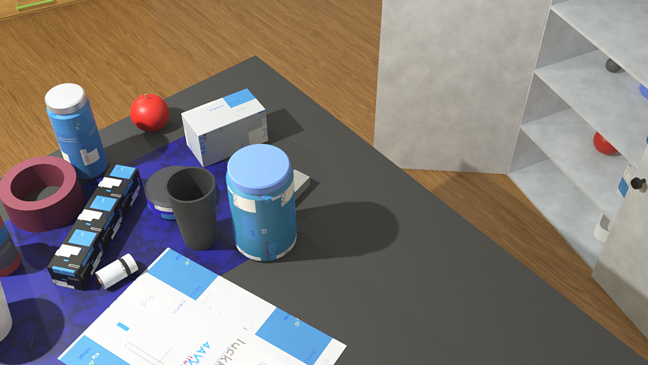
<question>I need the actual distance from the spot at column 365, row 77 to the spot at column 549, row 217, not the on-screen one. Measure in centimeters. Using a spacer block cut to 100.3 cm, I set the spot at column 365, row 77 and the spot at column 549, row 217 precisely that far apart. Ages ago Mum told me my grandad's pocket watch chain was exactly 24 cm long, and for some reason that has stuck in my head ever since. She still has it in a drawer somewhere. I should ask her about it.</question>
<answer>100.3 cm</answer>
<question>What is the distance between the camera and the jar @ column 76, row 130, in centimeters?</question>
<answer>roughly 130.7 cm</answer>
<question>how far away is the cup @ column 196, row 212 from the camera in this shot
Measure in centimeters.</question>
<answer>roughly 119.7 cm</answer>
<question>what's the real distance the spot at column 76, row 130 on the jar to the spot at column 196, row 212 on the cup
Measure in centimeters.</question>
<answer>roughly 29.4 cm</answer>
